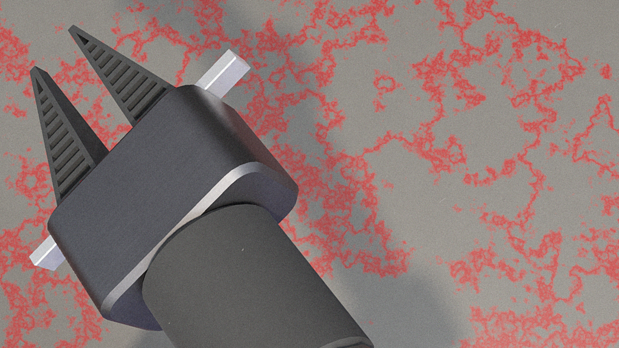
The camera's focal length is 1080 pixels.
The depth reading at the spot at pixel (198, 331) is 0.378 m.
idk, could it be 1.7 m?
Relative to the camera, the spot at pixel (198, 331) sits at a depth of 0.378 m.
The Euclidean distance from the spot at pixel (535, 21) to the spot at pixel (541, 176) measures 0.246 m.
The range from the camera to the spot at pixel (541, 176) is 1.633 m.
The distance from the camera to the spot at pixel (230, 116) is 0.428 m.
